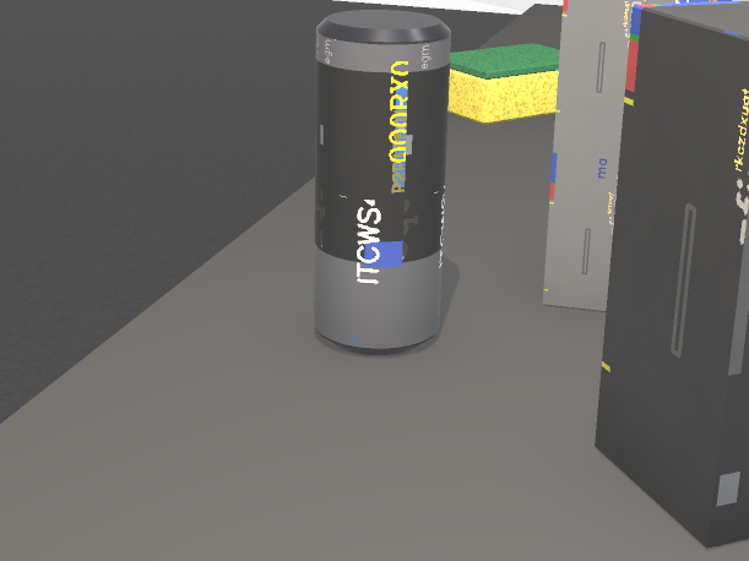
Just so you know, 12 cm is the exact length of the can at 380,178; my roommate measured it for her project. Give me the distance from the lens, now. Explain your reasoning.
Physical size ≈ 12.0 cm (your figure)
Opposite edges: (376, 354), (384, 10)
Size in the image = sqrt((384 - 376)^2 + (354 - 10)^2) = 344 px
Focal length ≈ 1240 px
Distance = focal length * physical size / size in the image = 1240 * 12.0 / 344 = 43.3 cm
